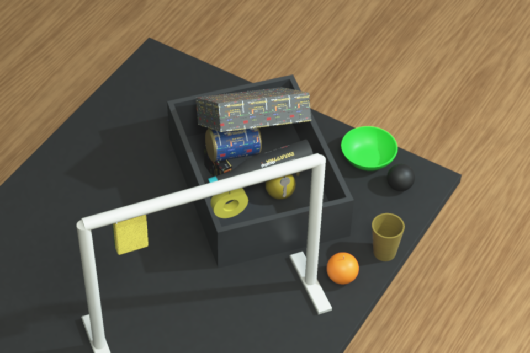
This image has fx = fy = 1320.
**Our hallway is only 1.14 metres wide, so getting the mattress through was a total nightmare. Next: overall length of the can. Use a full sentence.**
The span of the can along its longest direction is 0.12 metres.

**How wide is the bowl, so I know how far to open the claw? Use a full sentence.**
Width-wise, the bowl comes in at 0.13 metres.

